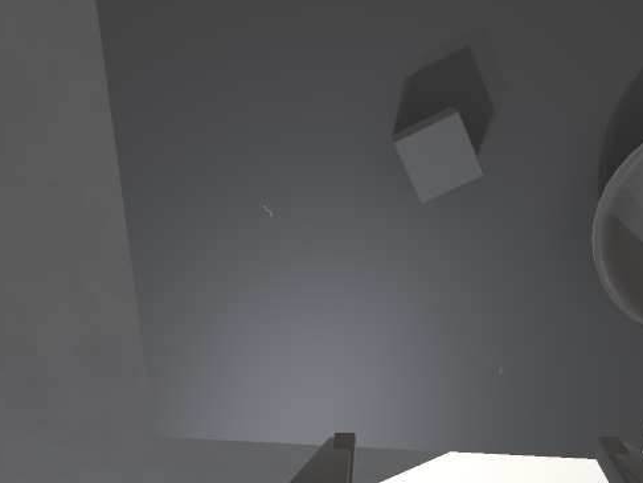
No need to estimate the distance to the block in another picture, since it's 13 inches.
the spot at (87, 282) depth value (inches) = 15.6
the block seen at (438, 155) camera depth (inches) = 11.8
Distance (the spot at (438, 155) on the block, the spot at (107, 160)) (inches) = 8.7
